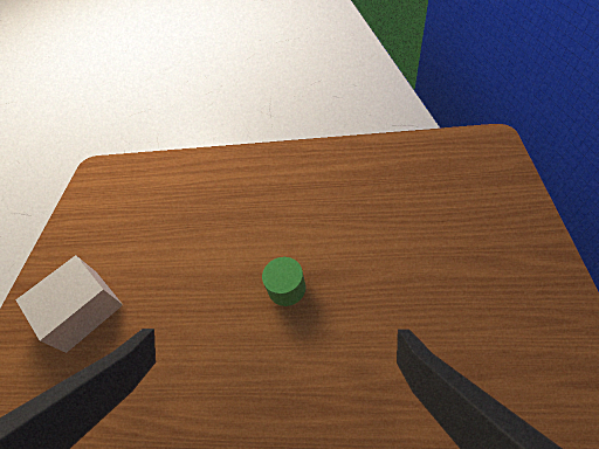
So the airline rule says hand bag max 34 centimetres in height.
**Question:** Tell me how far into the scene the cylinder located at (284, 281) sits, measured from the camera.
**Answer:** About 24.8 centimetres

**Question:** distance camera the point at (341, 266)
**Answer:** About 27.4 centimetres

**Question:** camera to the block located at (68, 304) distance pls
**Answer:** About 25.1 centimetres

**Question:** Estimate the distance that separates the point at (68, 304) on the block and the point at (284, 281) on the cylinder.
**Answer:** About 15.4 centimetres

